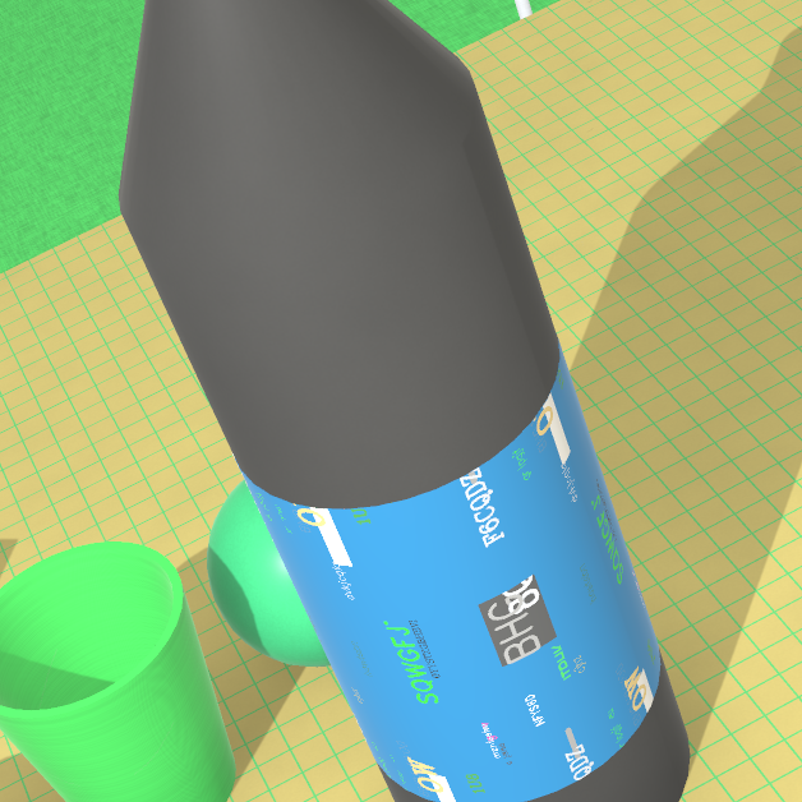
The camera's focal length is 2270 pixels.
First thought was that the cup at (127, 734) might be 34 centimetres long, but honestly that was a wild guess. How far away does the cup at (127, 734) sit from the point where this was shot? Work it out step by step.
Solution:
Actual size ≈ 9.4 cm
Opposite edges: (19, 574), (226, 800)
Apparent size = sqrt((226 - 19)^2 + (800 - 574)^2) = 306 px
Depth = focal length * actual size / apparent size = 2270 * 9.4 / 306 = 69.7 cm
